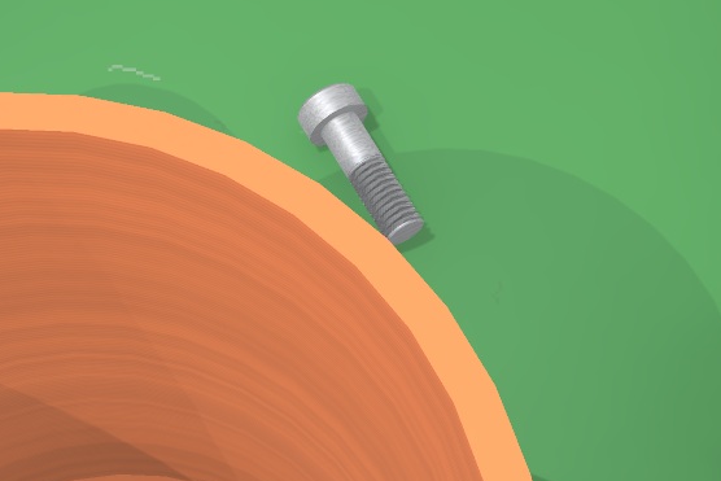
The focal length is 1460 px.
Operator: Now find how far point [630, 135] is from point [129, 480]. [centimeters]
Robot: 8.7
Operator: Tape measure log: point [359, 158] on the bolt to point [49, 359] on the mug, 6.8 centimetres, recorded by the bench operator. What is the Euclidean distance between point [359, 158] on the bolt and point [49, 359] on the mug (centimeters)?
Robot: 6.8
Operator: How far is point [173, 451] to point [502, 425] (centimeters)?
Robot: 8.5
